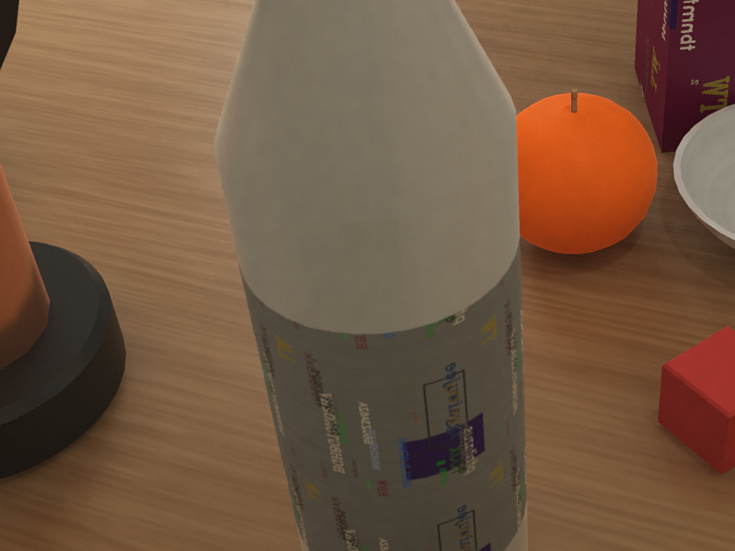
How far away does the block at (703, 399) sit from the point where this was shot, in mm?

446 mm

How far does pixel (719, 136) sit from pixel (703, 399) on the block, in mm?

172 mm

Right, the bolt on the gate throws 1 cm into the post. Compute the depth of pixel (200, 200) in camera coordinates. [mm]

611 mm

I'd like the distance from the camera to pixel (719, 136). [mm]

575 mm

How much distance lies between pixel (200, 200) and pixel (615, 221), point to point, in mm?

203 mm

